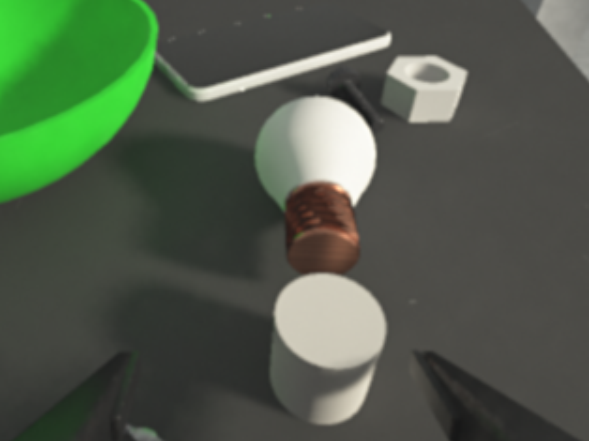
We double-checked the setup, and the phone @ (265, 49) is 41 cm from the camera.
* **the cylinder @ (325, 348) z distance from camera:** 18 cm.
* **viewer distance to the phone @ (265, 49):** 41 cm.
